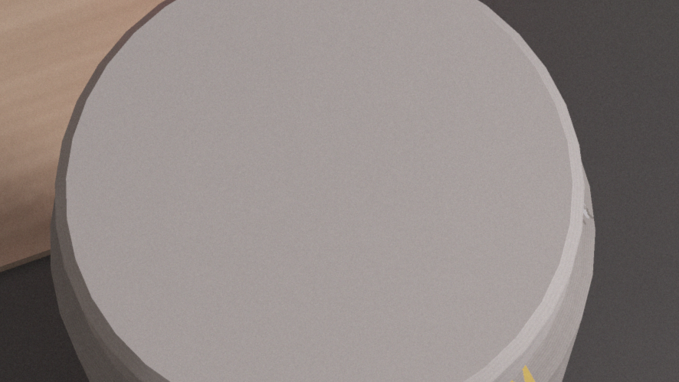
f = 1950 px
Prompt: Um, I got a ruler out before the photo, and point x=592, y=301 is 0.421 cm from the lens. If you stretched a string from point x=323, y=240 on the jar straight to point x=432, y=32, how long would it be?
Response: Around 0.039m, point to point.

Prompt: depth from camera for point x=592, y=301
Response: 0.421 cm can't be right. It looks like about 0.421m.

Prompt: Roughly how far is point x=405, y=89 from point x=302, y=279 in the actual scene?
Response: The distance is about 0.035m.

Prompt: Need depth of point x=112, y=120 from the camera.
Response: 0.3m, roughly.

